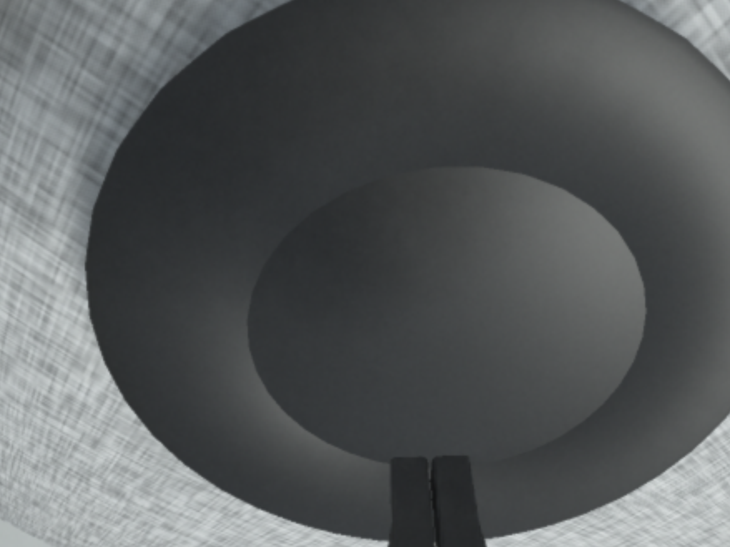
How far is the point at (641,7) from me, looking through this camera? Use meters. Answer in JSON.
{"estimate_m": 0.09}
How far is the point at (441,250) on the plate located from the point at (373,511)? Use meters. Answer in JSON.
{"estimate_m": 0.117}
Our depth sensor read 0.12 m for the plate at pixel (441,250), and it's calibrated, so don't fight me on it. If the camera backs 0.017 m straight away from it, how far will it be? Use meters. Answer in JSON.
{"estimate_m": 0.137}
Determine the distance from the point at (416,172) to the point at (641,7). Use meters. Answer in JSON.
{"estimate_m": 0.061}
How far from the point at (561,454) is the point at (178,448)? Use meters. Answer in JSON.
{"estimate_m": 0.13}
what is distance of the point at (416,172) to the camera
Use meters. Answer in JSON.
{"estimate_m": 0.109}
